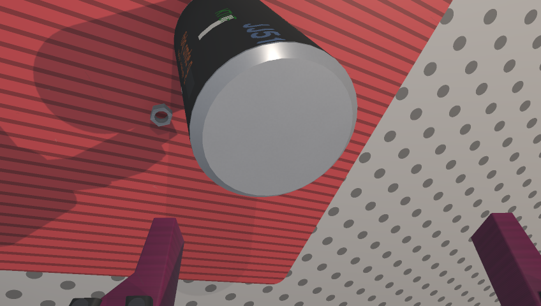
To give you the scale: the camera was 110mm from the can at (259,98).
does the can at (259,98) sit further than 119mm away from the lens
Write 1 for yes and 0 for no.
0
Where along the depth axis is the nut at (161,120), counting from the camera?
~219mm
